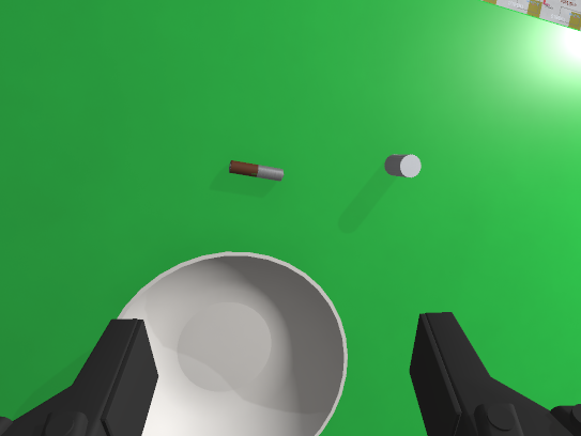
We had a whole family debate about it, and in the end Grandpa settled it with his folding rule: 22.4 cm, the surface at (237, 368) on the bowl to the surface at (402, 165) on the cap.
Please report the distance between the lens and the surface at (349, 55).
~36.9 cm.
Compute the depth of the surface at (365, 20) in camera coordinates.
~36.8 cm.
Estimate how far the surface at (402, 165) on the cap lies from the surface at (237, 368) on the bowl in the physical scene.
22.4 cm.
